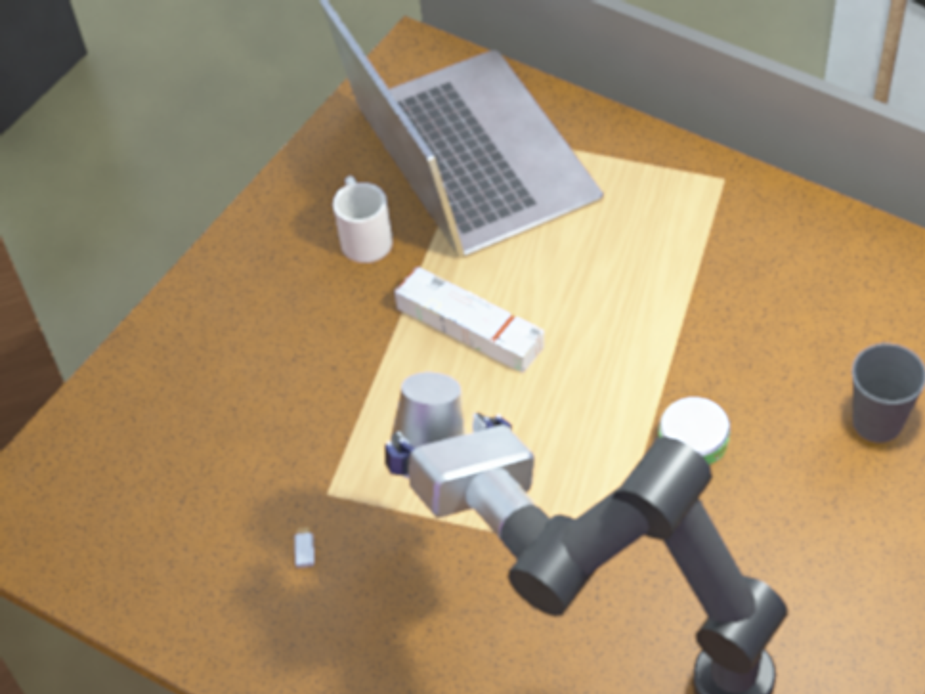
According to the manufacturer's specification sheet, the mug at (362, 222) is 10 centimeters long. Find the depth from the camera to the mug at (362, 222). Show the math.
Actual size = 10.0 cm (from the question)
Edge pixels: (356, 185), (369, 260)
Size in the image = √((369 - 356)² + (260 - 185)²) = 76 px
Focal length ≈ 1720 px
Distance = focal length × actual size / size in the image = 1720 × 10.0 / 76 = 226.3 cm
